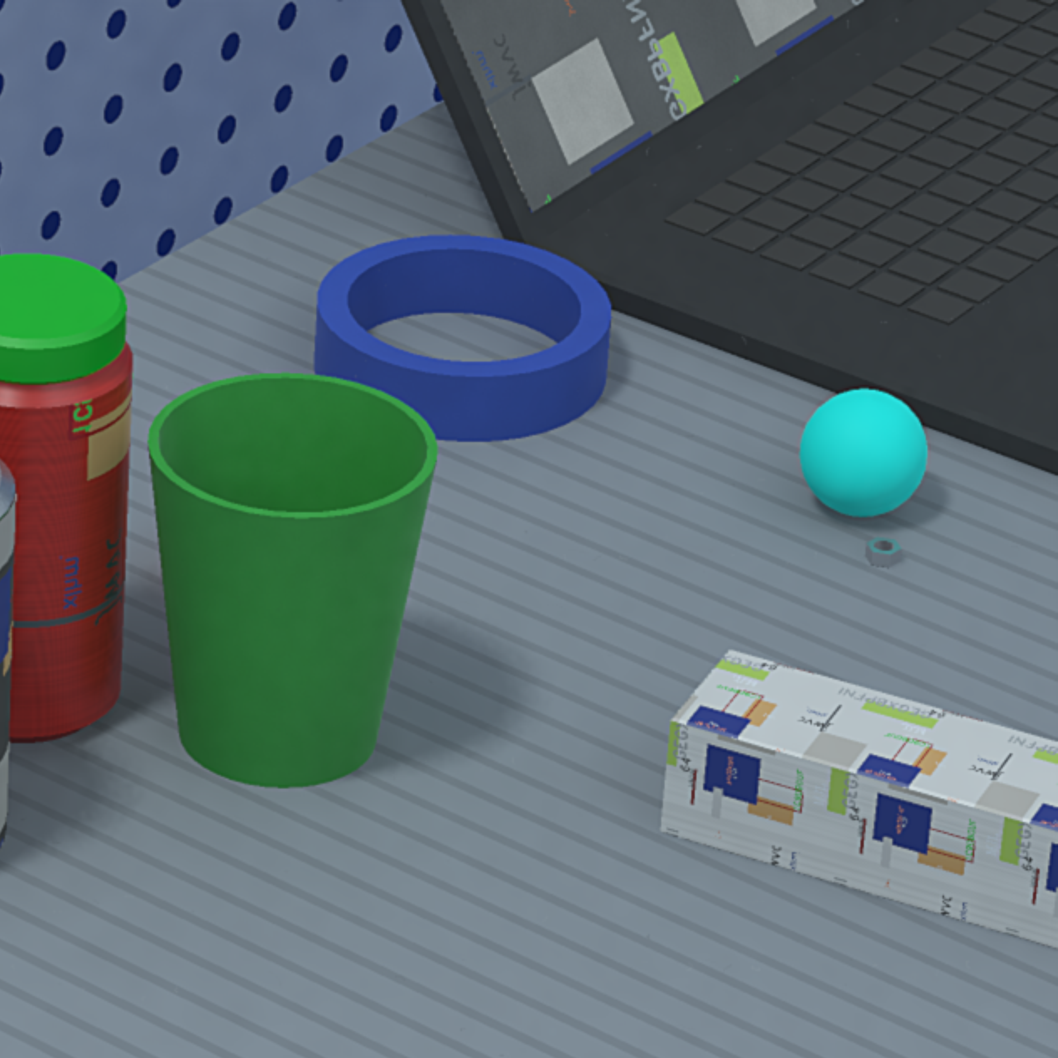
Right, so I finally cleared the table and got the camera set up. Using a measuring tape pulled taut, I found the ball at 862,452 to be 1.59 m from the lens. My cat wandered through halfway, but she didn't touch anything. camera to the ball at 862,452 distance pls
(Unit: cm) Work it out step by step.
Distance from the camera = 159.0 cm (as stated)
No estimate is needed, so the answer is 159.0 cm.
